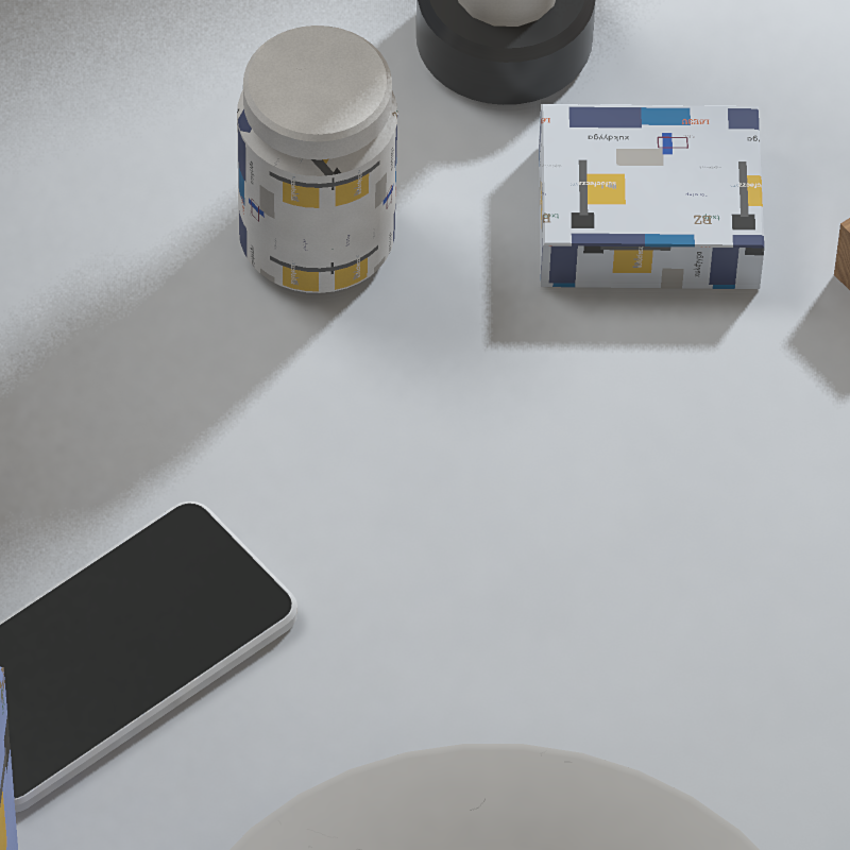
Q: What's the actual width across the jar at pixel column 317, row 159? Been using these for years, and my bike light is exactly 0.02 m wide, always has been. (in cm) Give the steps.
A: Distance from the camera ≈ 214.6 cm
Endpoints: (238, 159), (395, 159)
Size in the image = 395 − 238 = 157 px
Focal length ≈ 5600 px
True size = distance from the camera × size in the image / focal length = 214.6 × 157 / 5600 = 6.0 cm
